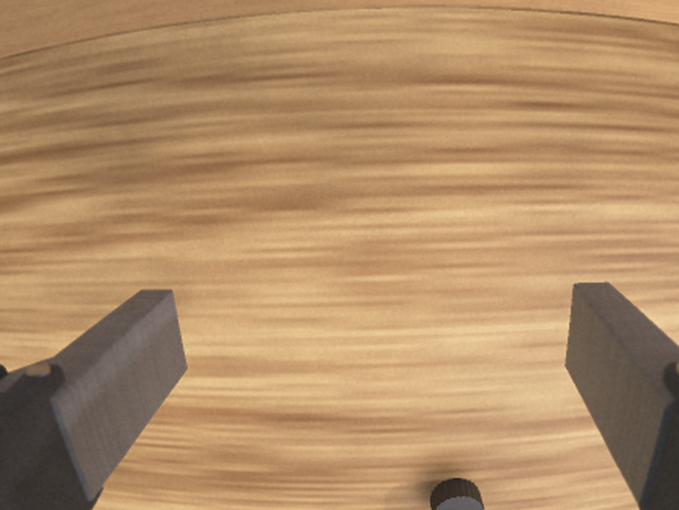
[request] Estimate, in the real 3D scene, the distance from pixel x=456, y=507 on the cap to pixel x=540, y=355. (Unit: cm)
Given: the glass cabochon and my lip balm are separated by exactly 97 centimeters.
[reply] 7.4 centimetres
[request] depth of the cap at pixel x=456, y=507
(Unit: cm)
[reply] 20.4 centimetres
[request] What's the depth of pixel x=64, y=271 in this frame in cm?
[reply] 21.6 centimetres
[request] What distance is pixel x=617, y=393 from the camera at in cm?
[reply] 8.3 centimetres
